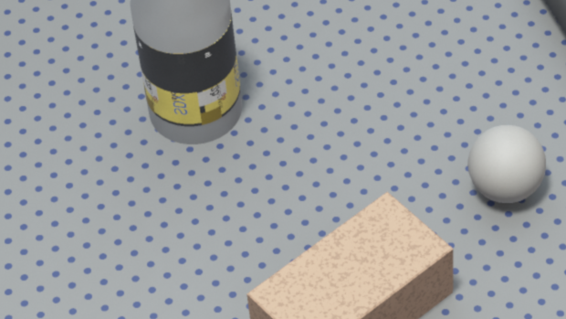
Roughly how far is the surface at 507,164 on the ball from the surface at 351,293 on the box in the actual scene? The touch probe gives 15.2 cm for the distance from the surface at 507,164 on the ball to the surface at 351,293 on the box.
15.2 cm

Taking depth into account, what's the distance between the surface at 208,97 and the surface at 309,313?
20.4 cm

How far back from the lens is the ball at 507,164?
138.6 cm

